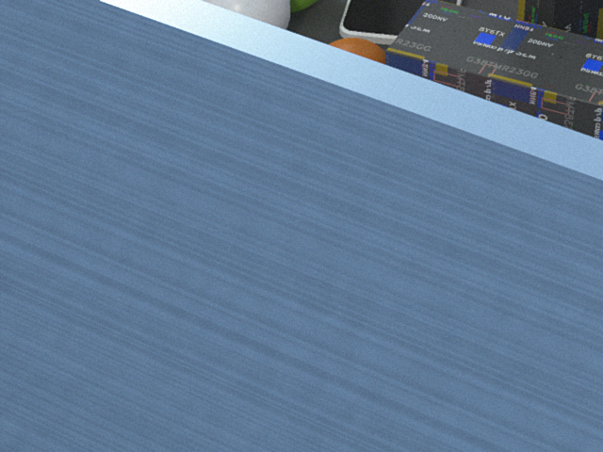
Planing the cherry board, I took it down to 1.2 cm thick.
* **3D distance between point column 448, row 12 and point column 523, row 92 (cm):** 9.1
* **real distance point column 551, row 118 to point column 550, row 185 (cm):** 53.2
